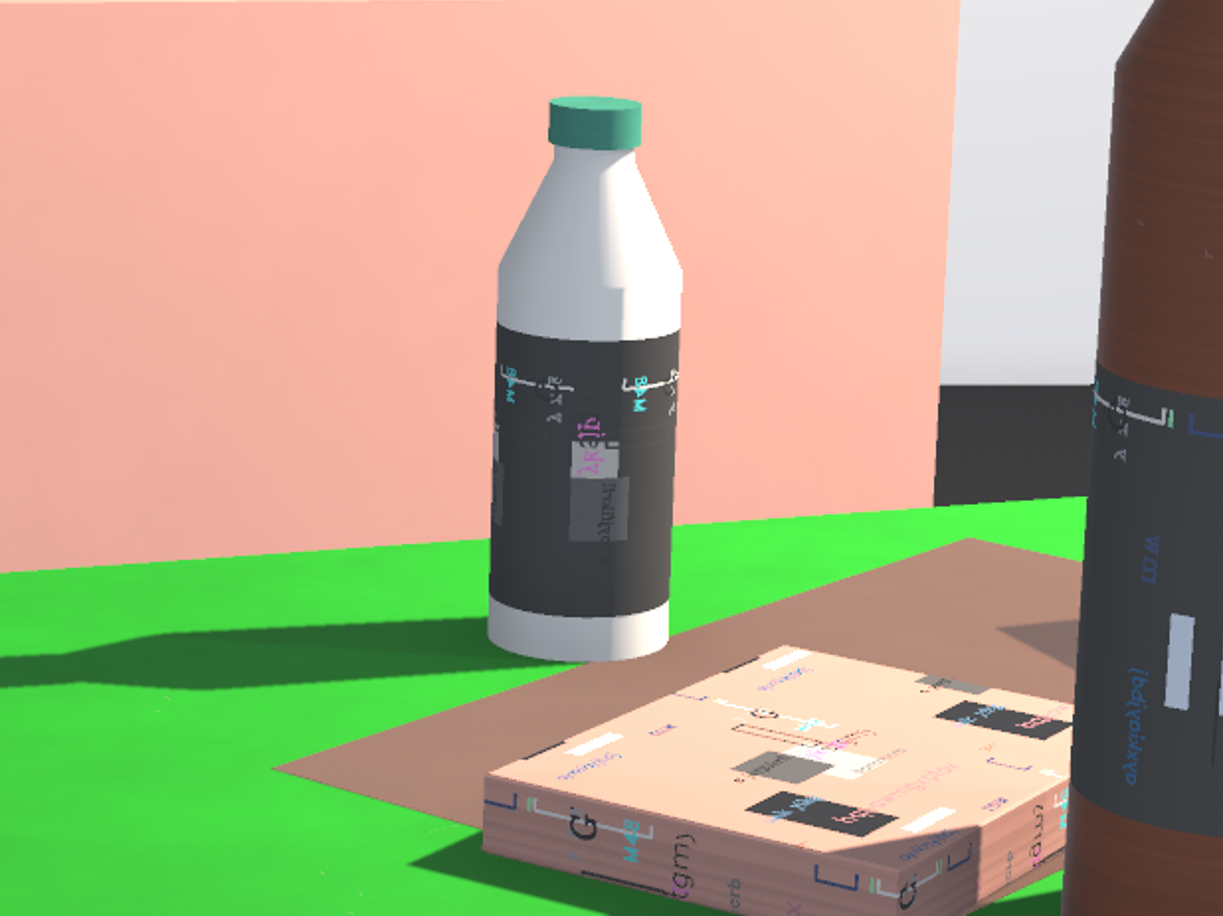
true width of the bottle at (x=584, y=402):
2.3 inches
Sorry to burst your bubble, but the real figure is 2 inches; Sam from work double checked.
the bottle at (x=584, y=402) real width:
2 inches
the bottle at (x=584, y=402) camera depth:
42.4 inches
